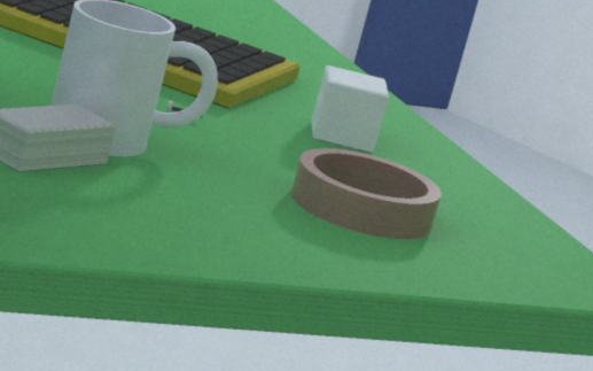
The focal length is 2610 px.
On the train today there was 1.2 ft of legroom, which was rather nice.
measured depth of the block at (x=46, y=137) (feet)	5.2
